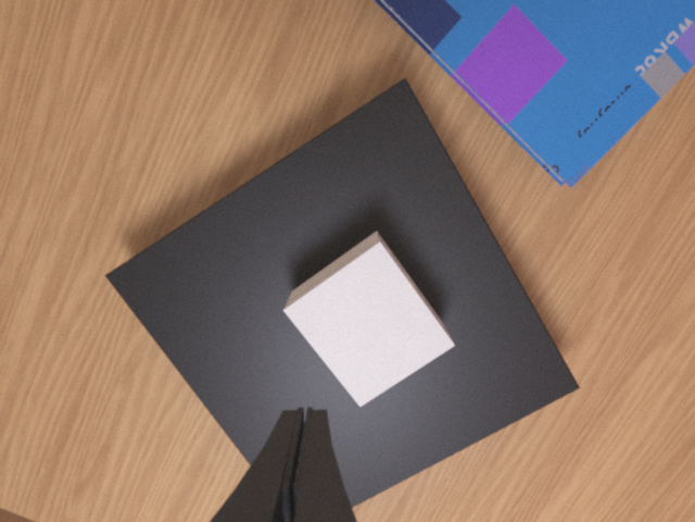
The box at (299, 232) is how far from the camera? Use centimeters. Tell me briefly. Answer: Approximately 19.3cm.
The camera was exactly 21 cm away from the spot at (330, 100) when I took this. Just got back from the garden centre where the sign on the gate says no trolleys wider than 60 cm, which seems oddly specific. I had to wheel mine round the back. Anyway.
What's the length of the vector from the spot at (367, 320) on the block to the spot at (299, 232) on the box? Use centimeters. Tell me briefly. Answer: It comes to 4.9cm.
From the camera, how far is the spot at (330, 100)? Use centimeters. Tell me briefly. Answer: 21cm, as you mentioned.
